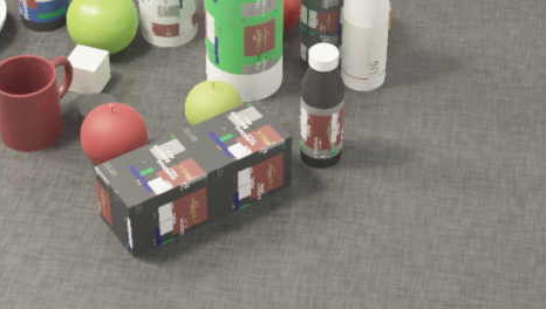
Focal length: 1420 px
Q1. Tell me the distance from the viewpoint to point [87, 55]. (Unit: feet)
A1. I'd estimate 5.4 ft.

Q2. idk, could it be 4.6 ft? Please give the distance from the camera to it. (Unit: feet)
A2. 5.4 ft from the camera.

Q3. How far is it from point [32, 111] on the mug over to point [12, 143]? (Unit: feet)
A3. Somewhere around 0.2 ft.

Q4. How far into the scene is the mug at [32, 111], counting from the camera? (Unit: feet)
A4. 5 ft, roughly.

